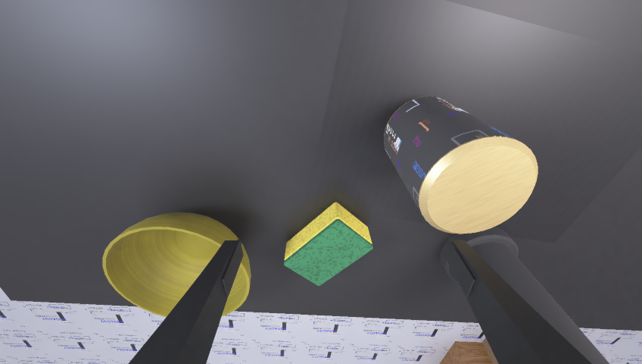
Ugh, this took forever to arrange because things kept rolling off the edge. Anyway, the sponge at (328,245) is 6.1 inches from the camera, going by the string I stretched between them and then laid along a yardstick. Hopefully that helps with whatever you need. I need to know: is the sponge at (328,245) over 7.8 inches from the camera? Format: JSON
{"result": false}

